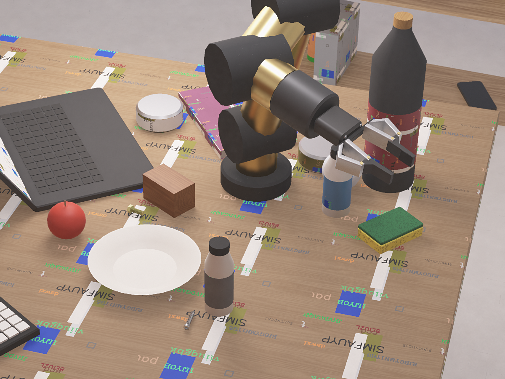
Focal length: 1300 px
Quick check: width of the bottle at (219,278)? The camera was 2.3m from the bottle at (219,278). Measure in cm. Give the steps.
Depth = 230.0 cm (as stated)
Opposite edges: (204, 276), (233, 276)
Size in pixels = 233 - 204 = 29 px
Real size = depth * size in pixels / focal length = 230.0 * 29 / 1300 = 5.1 cm
